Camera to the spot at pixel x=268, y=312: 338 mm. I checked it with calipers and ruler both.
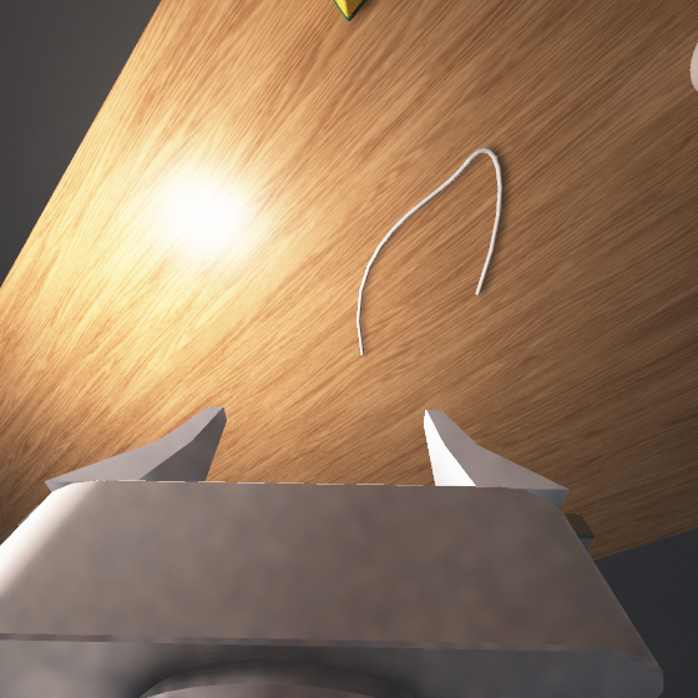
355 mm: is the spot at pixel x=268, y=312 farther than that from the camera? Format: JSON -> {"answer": false}
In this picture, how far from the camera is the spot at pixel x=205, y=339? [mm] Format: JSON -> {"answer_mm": 361}
